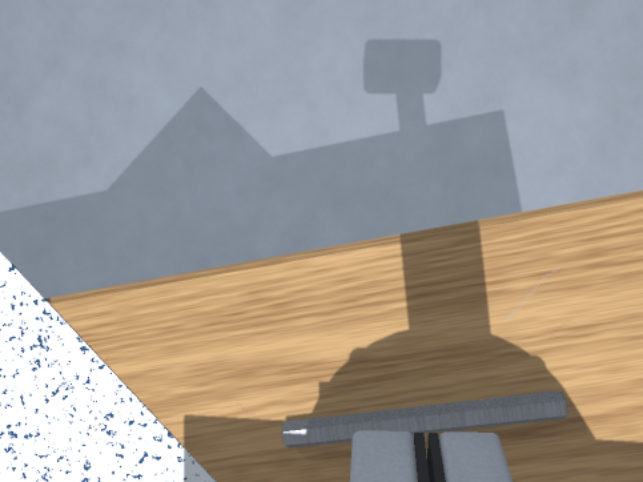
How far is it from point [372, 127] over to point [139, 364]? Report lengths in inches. 28.3
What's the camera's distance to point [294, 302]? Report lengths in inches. 5.6
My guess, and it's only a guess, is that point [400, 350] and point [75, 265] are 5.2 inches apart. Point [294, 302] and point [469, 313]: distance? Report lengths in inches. 1.7
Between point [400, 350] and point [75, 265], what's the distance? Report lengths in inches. 34.6
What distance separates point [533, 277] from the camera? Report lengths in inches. 5.2
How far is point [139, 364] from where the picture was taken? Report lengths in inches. 5.9
